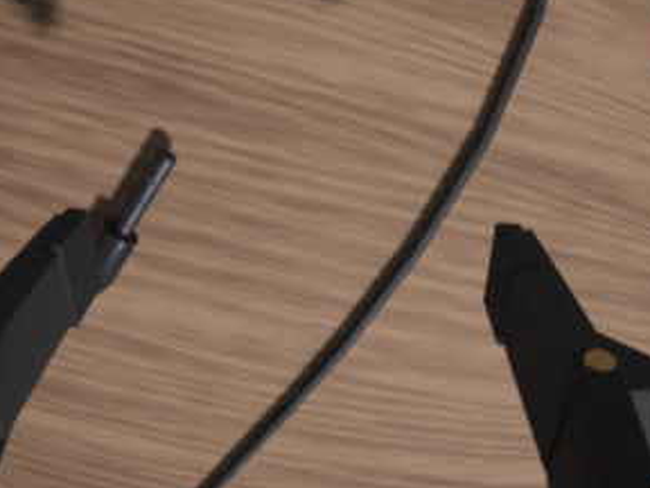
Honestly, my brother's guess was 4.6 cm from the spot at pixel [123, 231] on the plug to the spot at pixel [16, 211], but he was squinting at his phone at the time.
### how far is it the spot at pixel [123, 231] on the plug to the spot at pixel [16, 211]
4 cm

